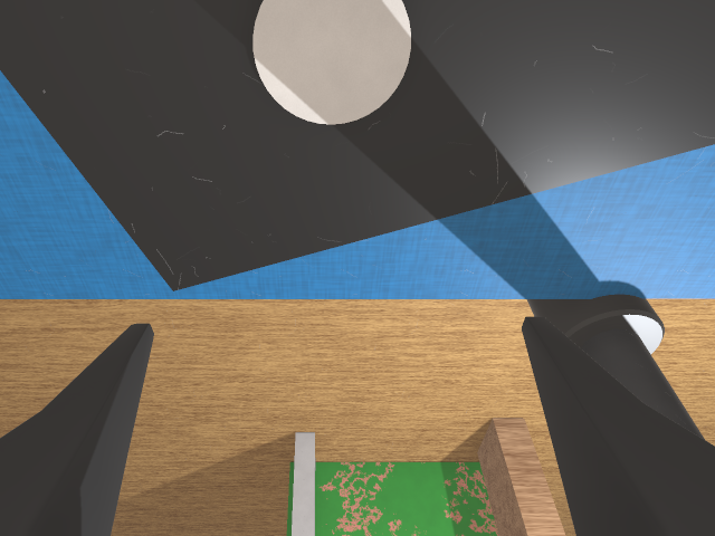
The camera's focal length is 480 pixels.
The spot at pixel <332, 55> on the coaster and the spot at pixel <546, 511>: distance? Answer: 158.5cm
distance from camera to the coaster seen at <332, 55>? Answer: 26.6cm
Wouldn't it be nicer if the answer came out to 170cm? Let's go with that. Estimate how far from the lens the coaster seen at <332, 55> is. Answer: 26.6cm
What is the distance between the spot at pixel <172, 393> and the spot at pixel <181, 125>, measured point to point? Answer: 141.5cm
